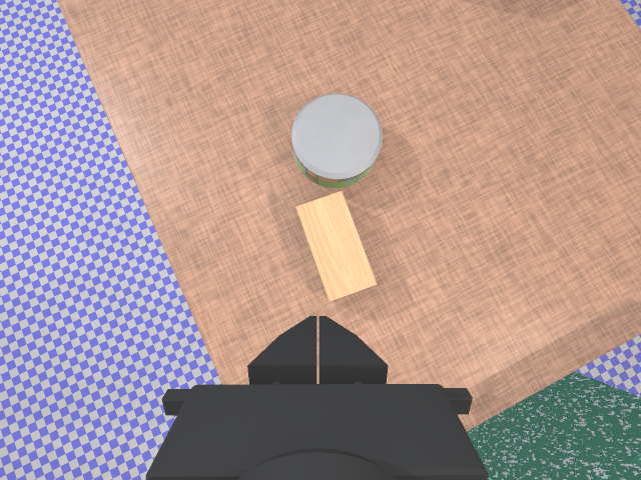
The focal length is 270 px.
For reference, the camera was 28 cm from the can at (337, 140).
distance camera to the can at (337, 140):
28 cm
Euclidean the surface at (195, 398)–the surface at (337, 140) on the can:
24.8 cm
